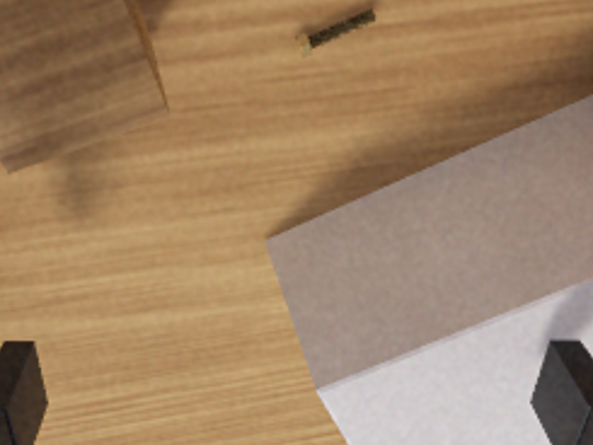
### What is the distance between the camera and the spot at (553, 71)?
6.8 inches

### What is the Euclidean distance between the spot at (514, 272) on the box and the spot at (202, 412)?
4.9 inches

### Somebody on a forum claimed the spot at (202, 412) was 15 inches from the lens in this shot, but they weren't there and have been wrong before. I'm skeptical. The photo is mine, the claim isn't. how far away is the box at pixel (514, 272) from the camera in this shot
6 inches

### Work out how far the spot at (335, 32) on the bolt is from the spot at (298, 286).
2.4 inches

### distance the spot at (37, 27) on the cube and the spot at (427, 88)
3.7 inches

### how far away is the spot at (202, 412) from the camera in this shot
9 inches

